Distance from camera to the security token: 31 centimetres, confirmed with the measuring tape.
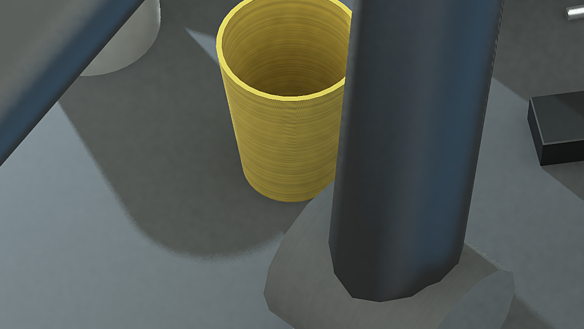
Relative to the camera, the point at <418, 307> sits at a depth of 118 centimetres.
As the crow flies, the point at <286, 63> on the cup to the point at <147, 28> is 11 centimetres.
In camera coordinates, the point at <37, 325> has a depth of 135 centimetres.
